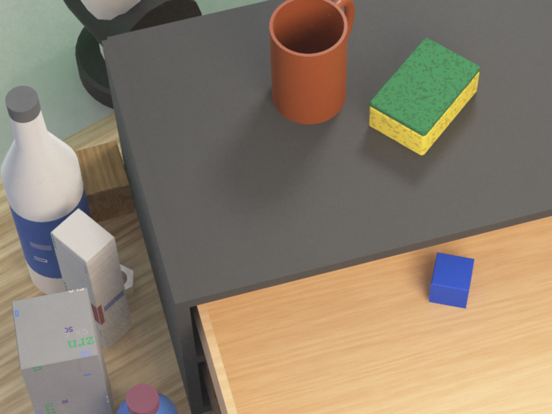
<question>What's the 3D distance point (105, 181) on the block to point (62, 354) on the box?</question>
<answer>0.32 metres</answer>
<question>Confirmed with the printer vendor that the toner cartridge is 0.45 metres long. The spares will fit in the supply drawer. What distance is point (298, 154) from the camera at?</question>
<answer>1.52 metres</answer>
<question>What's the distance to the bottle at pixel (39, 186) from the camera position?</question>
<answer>1.54 metres</answer>
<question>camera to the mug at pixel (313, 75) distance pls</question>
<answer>1.48 metres</answer>
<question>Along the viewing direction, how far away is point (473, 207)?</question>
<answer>1.49 metres</answer>
